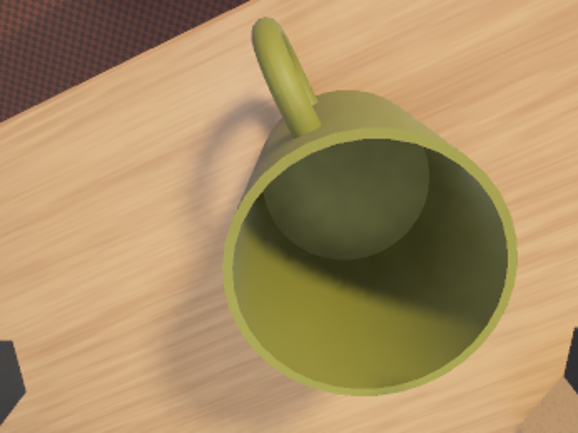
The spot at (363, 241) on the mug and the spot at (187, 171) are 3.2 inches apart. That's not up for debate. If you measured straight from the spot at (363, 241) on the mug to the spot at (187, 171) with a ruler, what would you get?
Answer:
3.2 inches
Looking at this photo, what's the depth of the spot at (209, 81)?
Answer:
8 inches
